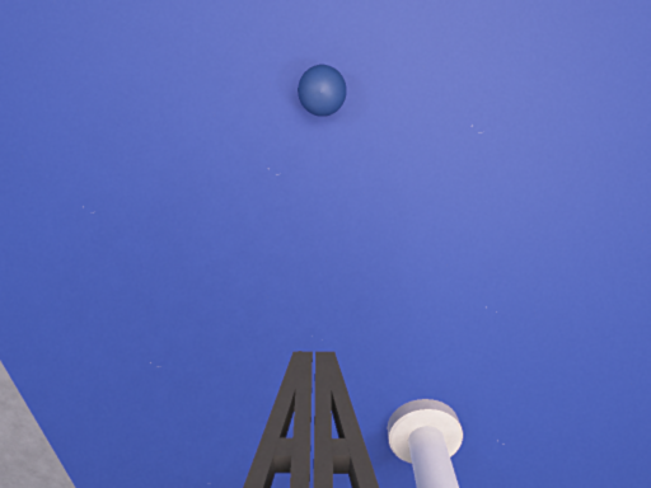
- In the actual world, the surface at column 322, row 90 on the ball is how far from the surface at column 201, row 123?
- About 128 millimeters.
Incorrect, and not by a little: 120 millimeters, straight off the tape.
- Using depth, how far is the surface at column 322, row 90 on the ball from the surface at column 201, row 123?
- 120 millimeters.
